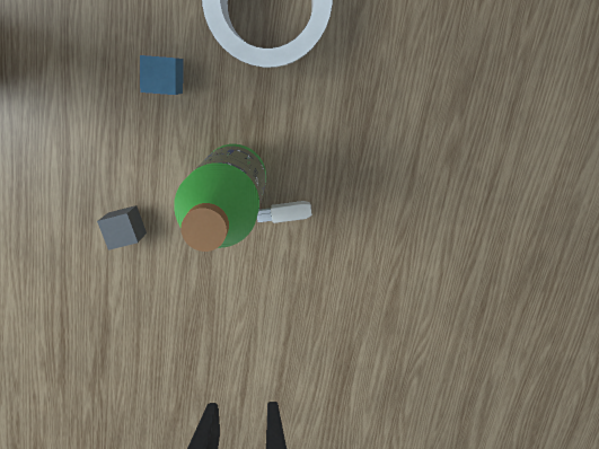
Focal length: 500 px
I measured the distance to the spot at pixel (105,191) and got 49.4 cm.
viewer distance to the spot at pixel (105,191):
49.4 cm.
